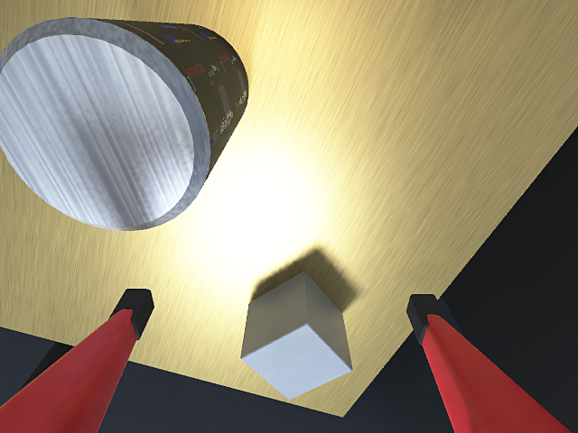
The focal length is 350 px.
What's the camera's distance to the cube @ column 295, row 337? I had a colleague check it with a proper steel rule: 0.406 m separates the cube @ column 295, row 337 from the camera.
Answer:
Based on your figure, 0.406 m.
